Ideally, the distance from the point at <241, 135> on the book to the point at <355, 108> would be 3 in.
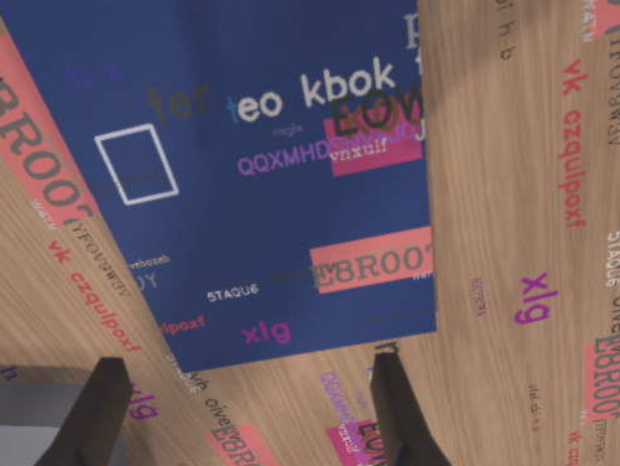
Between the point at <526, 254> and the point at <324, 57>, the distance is 5.8 in.
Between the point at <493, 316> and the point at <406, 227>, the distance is 3.5 in.
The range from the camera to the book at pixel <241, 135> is 6.8 in.
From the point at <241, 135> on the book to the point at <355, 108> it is 1.9 in.
